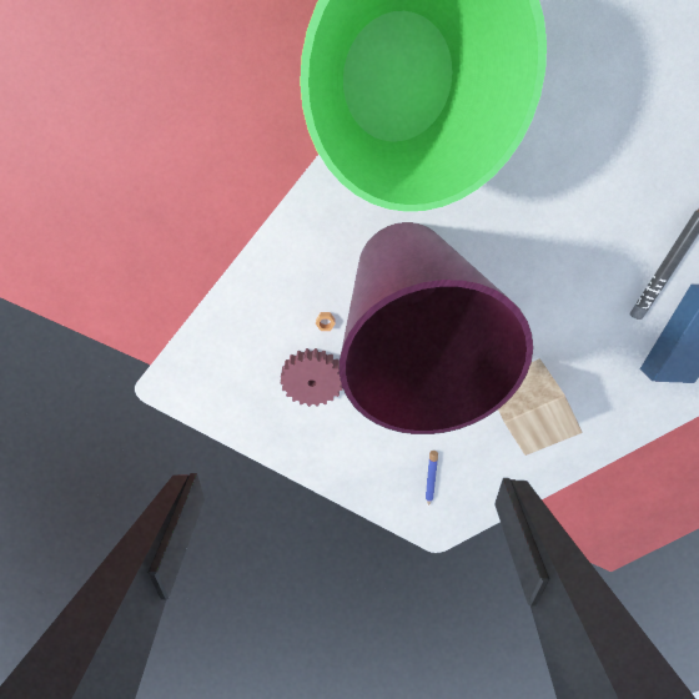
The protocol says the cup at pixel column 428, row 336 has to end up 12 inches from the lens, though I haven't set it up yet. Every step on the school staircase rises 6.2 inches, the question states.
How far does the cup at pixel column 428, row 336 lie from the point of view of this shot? 10.5 inches
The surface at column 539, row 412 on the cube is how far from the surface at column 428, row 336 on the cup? 4.4 inches
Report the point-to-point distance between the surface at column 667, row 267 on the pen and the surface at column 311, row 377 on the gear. 10.3 inches
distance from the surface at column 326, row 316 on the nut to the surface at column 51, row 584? 101.8 inches
